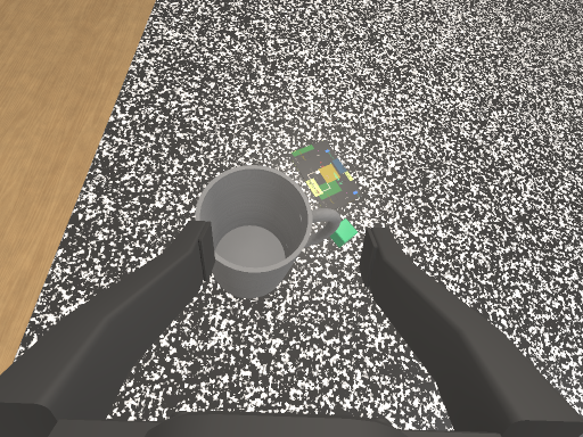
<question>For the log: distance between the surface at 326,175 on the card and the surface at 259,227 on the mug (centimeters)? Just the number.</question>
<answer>10.3</answer>
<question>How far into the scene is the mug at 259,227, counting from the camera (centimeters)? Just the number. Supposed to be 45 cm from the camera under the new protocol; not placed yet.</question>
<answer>31.1</answer>
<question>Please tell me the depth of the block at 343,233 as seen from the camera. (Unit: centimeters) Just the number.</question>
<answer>30.6</answer>
